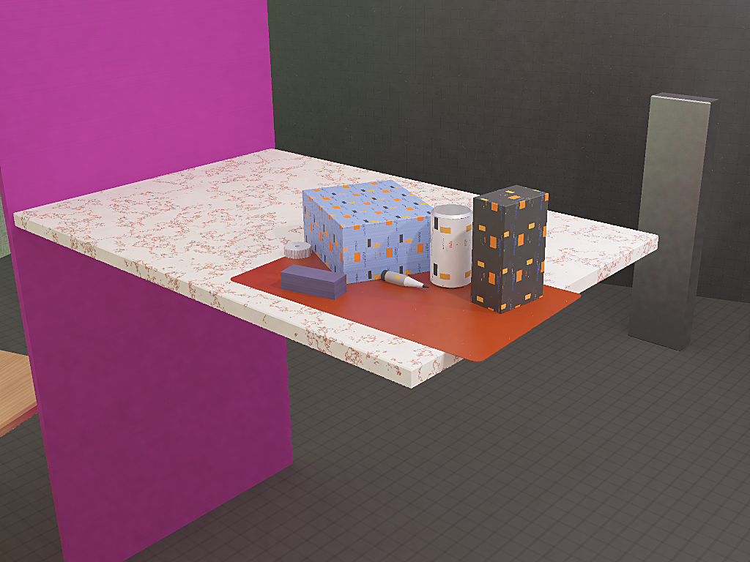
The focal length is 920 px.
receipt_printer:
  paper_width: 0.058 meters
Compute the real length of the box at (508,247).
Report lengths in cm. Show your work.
Depth: about 136.2 cm
Edge pixels: (506, 311), (511, 186)
Size in pixels = sqrt((511 - 506)^2 + (311 - 186)^2) = 125 px
Real size = depth * size in pixels / focal length = 136.2 * 125 / 920 = 18.5 cm
